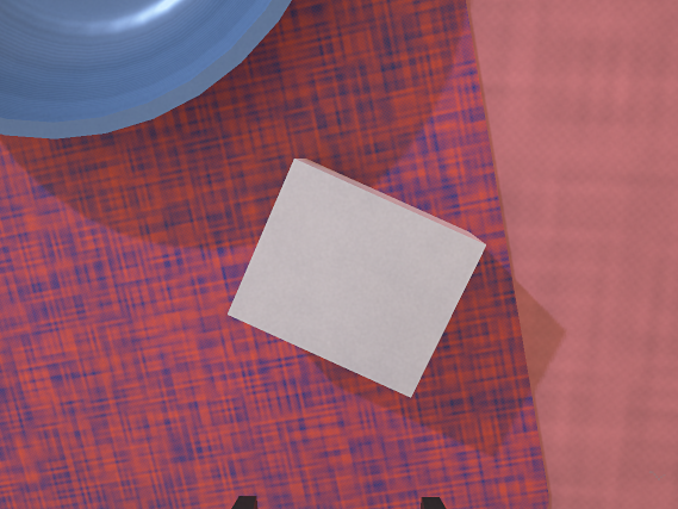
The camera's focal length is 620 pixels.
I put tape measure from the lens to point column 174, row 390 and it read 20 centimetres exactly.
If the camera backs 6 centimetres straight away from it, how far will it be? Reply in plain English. That comes to 26 centimetres.
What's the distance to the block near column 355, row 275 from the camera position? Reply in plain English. The z-distance from the camera to the block near column 355, row 275 is 16.2 centimetres.
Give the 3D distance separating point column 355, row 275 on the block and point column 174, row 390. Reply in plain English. The vector from point column 355, row 275 on the block to point column 174, row 390 has a length of 7.9 centimetres.
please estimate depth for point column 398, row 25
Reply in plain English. The depth at point column 398, row 25 is 17.9 centimetres.
